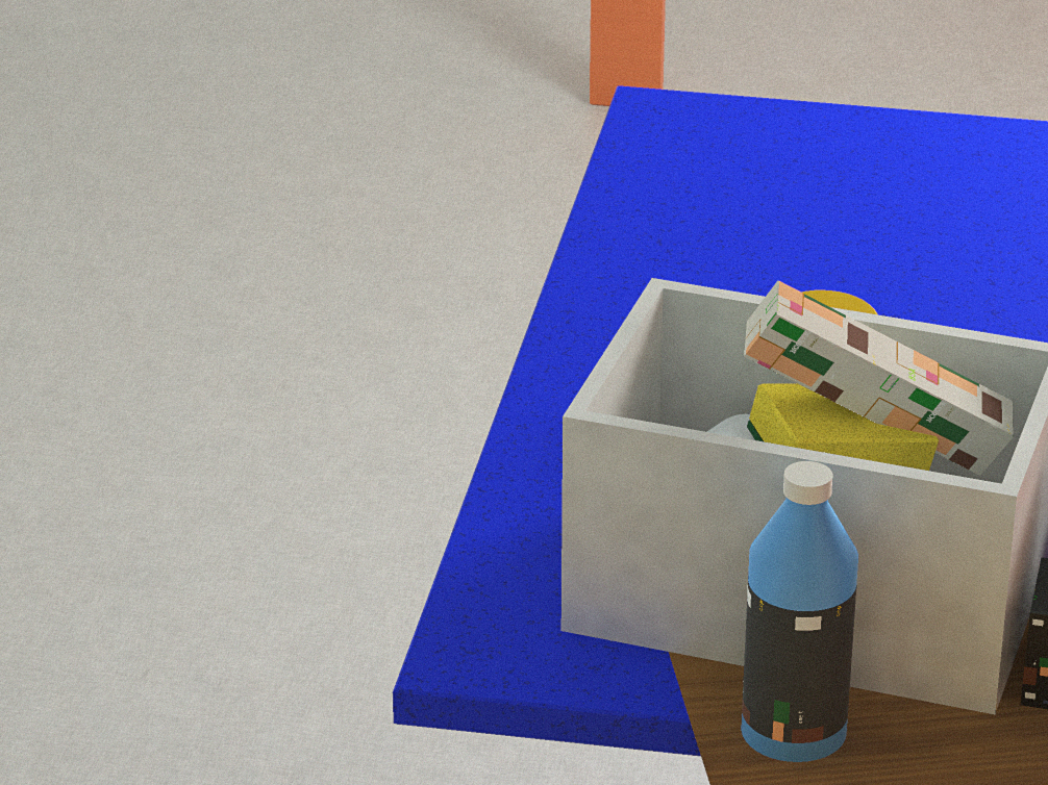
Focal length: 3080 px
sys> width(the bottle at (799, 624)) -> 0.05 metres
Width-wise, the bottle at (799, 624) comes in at 0.05 metres.
